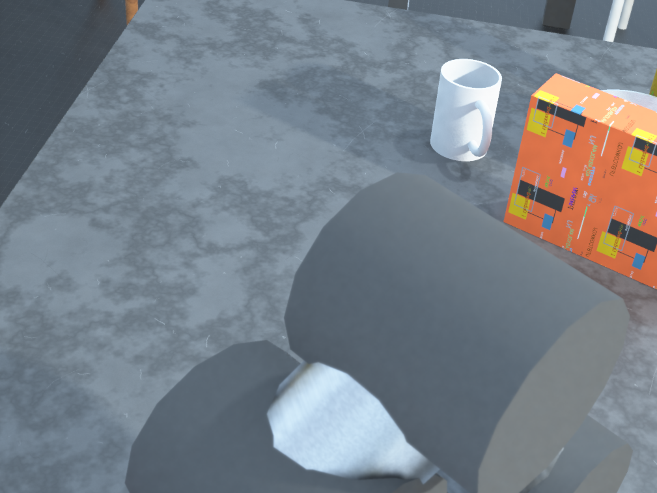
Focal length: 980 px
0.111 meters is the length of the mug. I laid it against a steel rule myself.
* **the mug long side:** 0.111 meters
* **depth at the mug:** 1.039 meters
